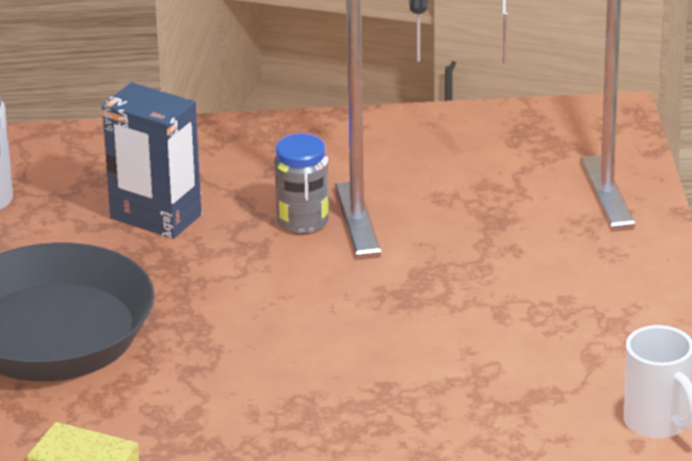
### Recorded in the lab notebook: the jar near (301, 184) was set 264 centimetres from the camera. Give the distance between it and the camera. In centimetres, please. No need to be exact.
It's 264 centimetres away.

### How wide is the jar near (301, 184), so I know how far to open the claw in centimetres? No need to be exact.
5 centimetres wide.

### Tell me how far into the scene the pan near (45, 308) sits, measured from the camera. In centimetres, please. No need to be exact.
That's 256 centimetres.

